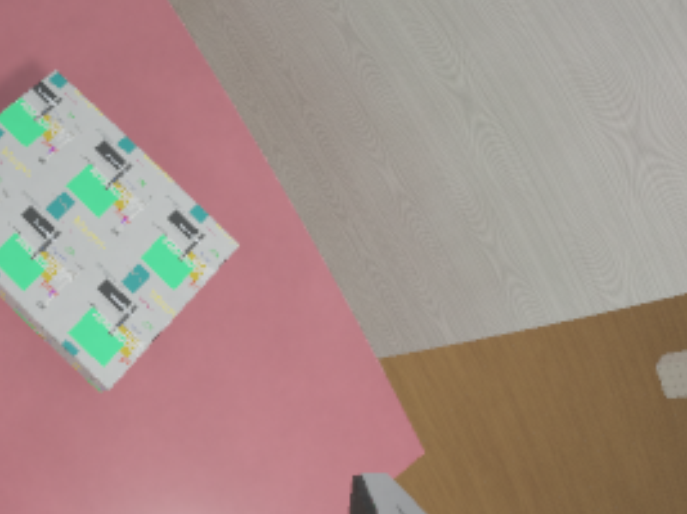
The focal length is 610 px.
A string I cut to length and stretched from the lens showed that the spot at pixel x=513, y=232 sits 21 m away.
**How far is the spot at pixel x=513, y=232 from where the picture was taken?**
That 21 m doesn't fit this picture. I'd estimate 21.1 inches.

